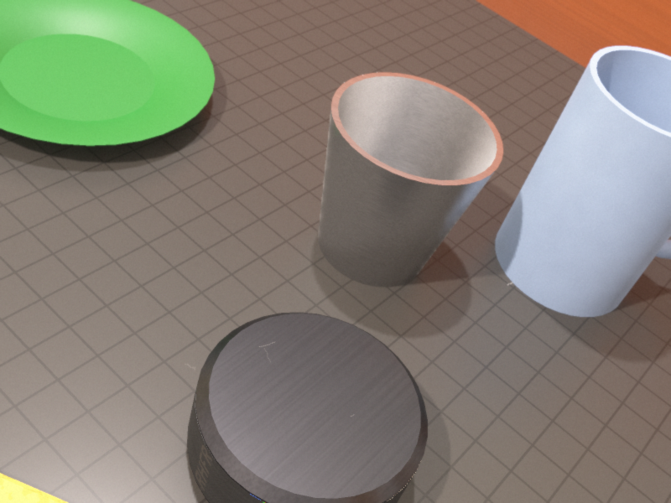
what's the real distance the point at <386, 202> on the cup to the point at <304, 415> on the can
The distance is about 100 millimeters.
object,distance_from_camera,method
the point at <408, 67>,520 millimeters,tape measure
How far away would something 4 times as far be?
Going by the figure you gave, it's 2080 millimeters.
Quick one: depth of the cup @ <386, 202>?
The camera is 327 millimeters from the cup @ <386, 202>.
